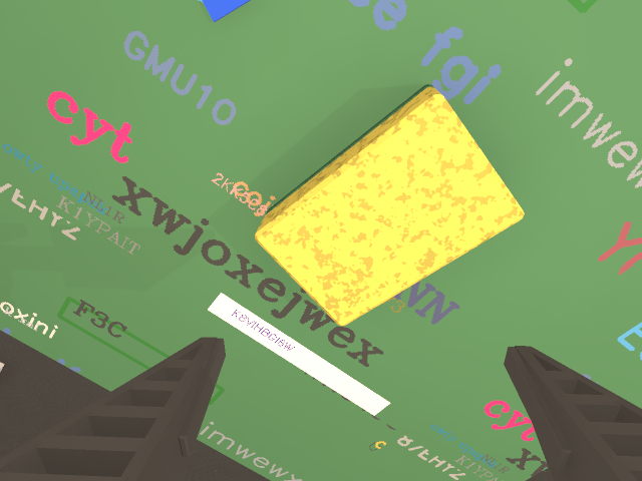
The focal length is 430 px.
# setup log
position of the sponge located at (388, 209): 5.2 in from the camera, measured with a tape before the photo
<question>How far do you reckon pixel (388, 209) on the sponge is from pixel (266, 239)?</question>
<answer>1.6 in</answer>
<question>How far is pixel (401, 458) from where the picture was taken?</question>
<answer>8.6 in</answer>
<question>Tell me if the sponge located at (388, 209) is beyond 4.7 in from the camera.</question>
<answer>Yep</answer>
